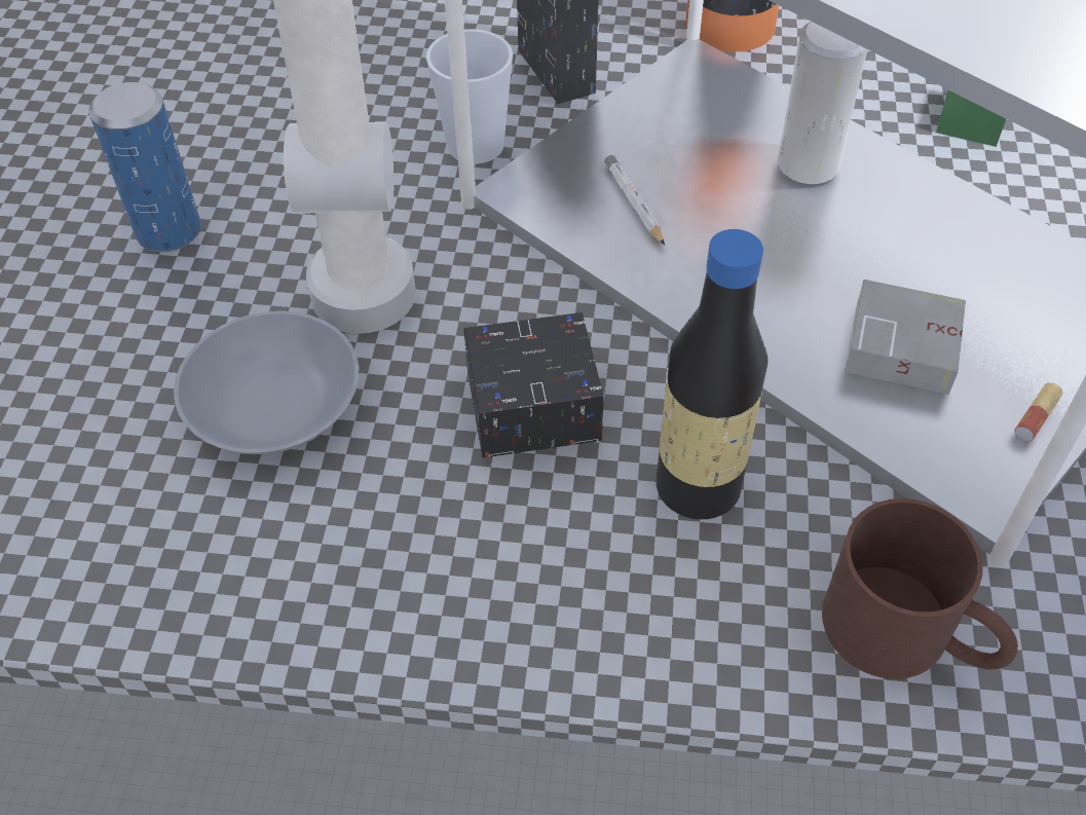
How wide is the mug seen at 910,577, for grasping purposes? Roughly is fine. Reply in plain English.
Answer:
Just about 9 cm.
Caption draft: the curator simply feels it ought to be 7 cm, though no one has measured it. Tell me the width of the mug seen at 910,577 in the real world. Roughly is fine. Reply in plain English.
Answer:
9 cm or so.
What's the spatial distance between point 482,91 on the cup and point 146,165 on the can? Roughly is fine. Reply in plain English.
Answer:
Around 27 cm, point to point.
